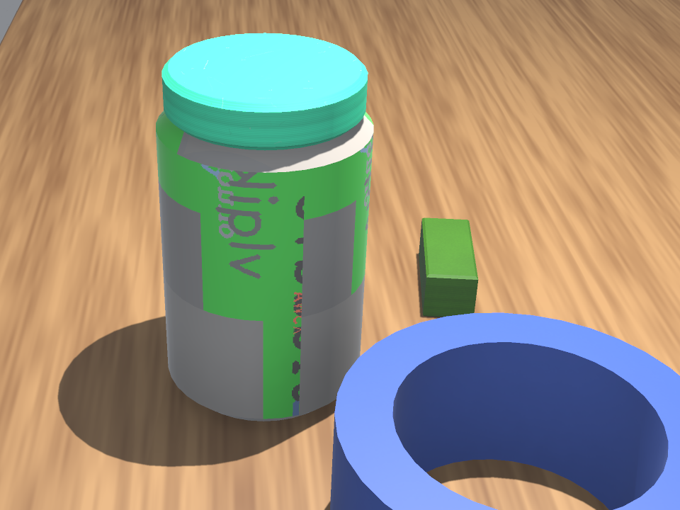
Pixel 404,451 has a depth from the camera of 29.1 cm.
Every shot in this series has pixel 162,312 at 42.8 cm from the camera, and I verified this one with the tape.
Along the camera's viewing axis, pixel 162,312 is 42.8 cm out.
